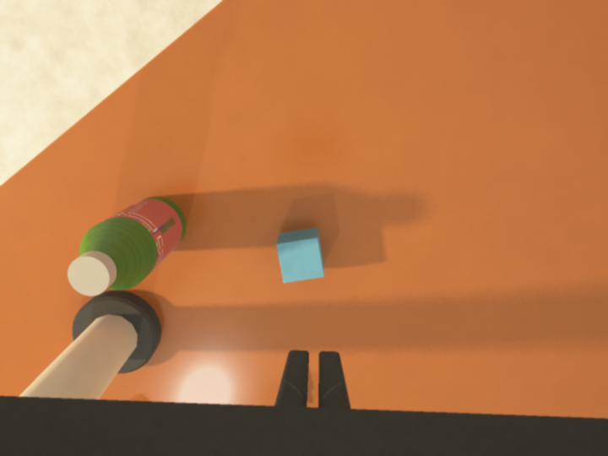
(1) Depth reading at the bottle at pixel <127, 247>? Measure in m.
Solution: 0.366 meters.
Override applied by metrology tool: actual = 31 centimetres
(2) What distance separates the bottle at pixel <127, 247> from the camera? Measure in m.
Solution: 0.31 meters.
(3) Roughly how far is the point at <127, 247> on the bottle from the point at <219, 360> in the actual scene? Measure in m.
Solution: 0.178 meters.
